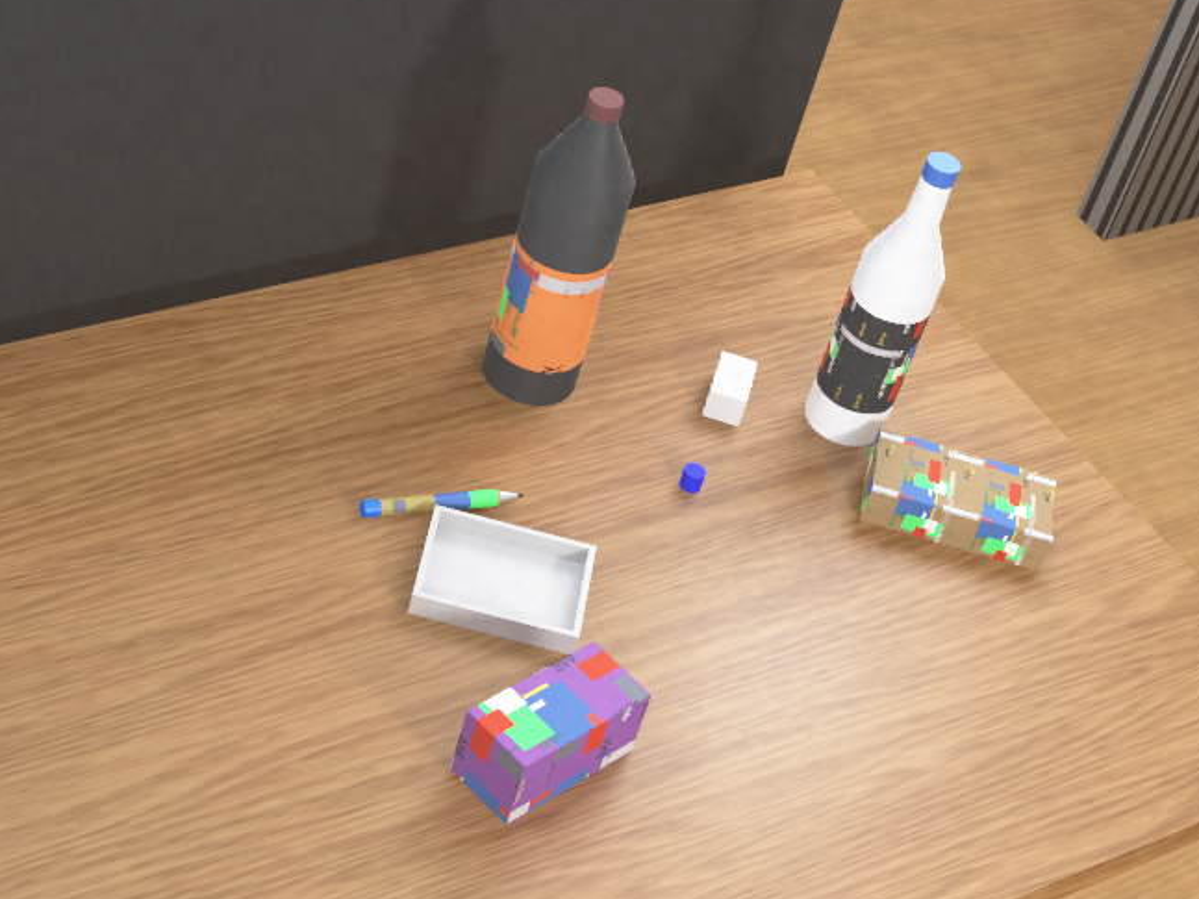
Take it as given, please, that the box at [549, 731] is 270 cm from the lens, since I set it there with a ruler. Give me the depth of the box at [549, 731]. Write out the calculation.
Depth = 270.0 cm (given)
There's nothing to calculate: the depth is 270.0 cm.
